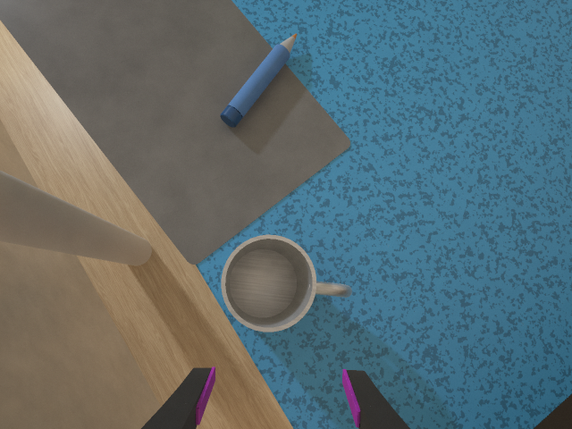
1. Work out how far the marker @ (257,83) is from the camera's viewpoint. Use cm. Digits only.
35.5
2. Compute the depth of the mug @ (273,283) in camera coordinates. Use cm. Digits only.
33.4
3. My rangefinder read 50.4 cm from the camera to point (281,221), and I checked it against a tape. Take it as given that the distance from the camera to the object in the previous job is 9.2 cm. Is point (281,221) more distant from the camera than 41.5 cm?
yes
